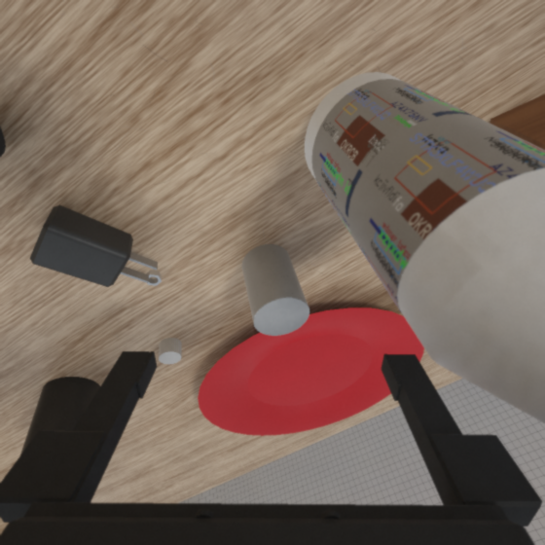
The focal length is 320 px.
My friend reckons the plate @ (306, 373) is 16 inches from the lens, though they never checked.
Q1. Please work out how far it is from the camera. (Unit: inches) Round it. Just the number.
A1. 14

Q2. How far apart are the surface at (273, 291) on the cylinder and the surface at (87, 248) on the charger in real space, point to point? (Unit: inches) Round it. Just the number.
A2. 4

